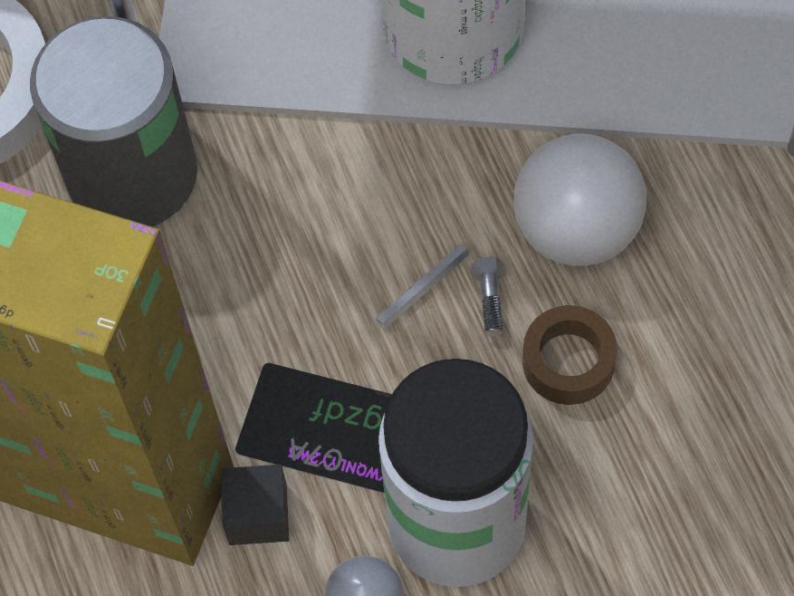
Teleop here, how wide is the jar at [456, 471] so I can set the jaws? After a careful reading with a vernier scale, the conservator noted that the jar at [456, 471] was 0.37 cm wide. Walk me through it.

0.37 cm can't be right, so I'll go by the picture.
Distance ≈ 91.3 cm
Edge pixels: (383, 480), (530, 465)
Apparent size = √((530 - 383)² + (480 - 465)²) = 148 px
Focal length ≈ 2000 px
True size = distance · apparent size / focal length = 91.3 · 148 / 2000 = 6.8 cm
